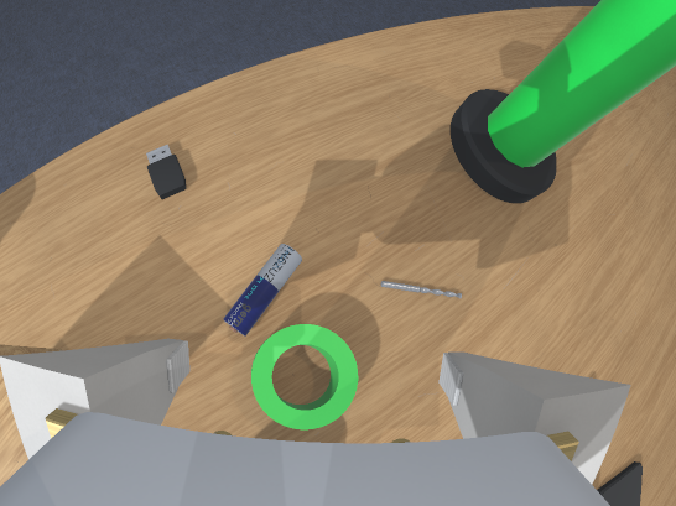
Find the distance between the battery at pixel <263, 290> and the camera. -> 0.18 m
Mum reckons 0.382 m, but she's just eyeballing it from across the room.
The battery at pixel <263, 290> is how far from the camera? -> 0.18 m
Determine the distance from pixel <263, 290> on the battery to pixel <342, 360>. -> 0.052 m
